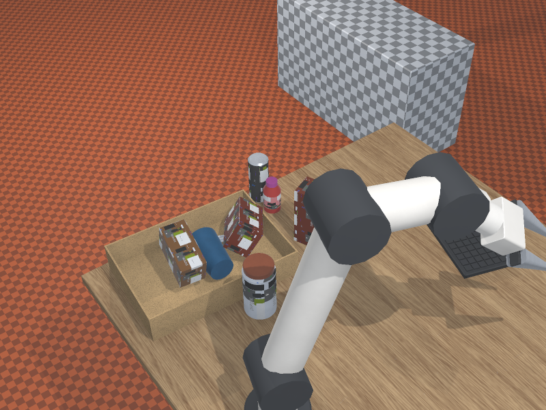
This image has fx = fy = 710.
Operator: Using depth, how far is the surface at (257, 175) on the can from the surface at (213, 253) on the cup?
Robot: about 0.27 m
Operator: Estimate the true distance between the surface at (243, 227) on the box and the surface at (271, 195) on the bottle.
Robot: about 0.19 m
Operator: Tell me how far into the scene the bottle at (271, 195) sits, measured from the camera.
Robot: about 1.82 m
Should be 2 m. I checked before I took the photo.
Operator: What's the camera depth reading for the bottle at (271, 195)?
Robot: 2 m
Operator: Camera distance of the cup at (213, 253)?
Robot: about 1.81 m
